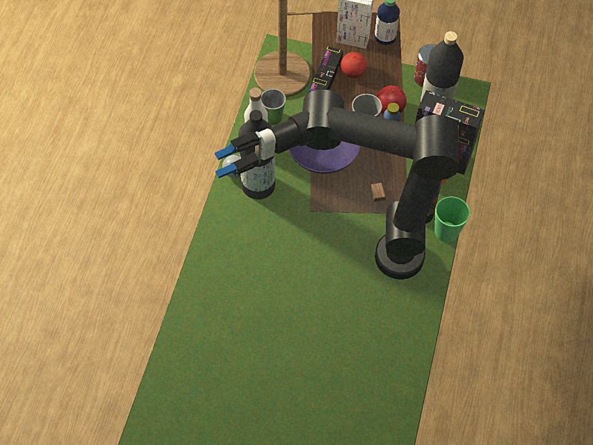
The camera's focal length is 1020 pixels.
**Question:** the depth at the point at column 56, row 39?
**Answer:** 4.01 m

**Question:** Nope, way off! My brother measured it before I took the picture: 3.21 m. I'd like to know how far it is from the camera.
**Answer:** 3.21 m

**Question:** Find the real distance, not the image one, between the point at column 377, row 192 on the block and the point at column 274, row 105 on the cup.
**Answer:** 0.31 m

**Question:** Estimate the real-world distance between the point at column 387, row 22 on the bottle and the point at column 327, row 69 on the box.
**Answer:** 0.17 m

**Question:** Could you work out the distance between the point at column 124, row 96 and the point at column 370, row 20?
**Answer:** 1.09 m

